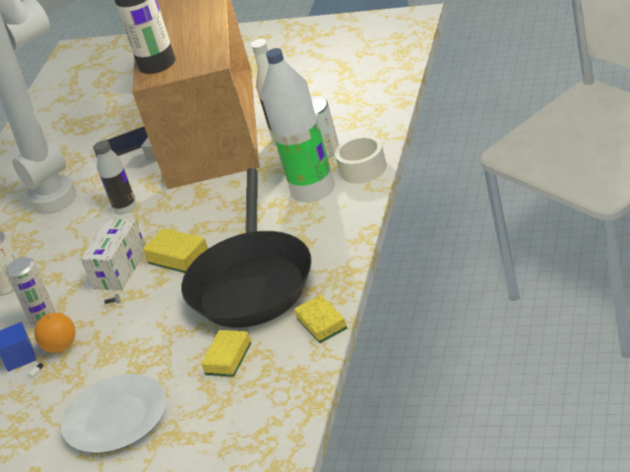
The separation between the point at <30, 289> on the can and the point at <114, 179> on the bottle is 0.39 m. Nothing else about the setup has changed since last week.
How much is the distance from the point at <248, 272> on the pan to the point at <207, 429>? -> 0.45 m
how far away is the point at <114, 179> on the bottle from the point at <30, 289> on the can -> 0.39 m
